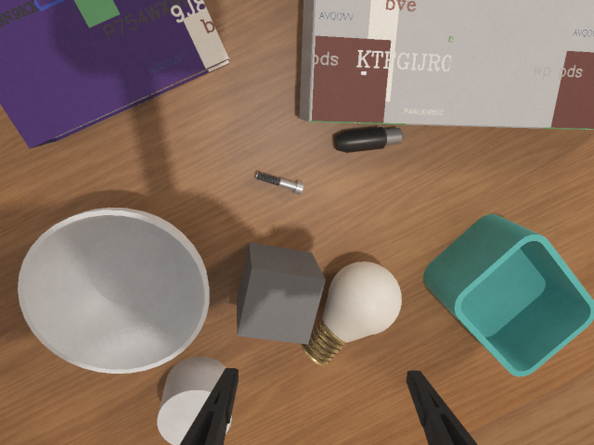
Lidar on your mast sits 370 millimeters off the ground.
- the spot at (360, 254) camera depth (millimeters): 317
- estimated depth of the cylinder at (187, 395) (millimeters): 286
